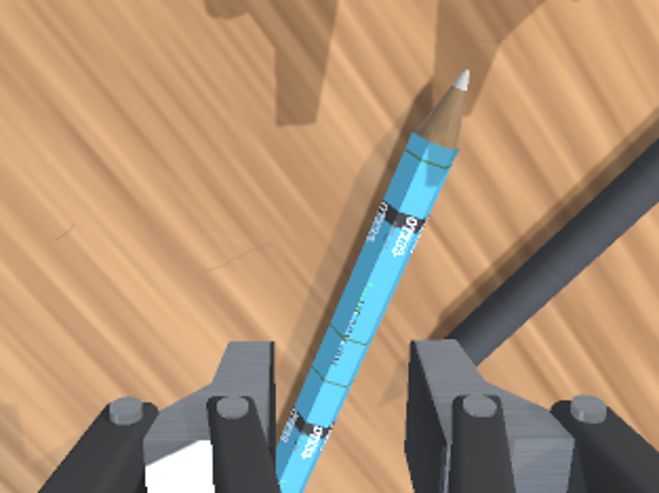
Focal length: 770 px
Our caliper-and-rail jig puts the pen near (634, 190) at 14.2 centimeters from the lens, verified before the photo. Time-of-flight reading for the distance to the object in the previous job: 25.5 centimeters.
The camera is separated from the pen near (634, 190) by 14.2 centimeters.
